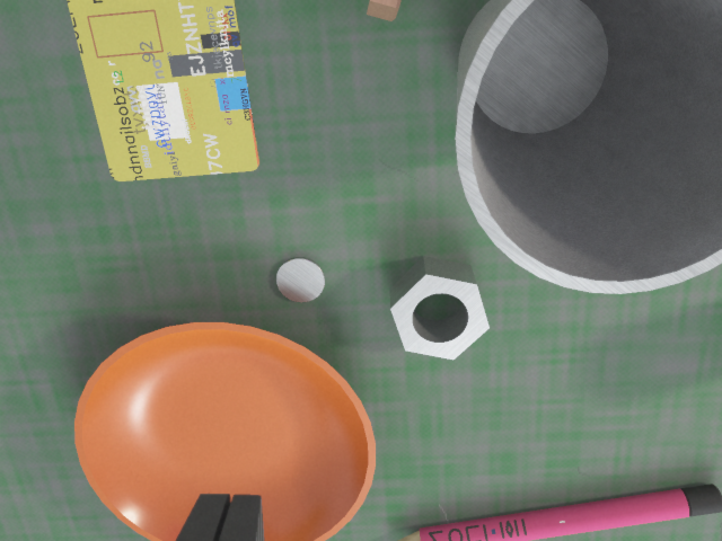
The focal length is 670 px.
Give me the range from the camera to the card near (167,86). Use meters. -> 0.226 metres
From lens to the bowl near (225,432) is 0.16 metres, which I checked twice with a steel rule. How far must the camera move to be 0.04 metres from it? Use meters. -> 0.12 metres
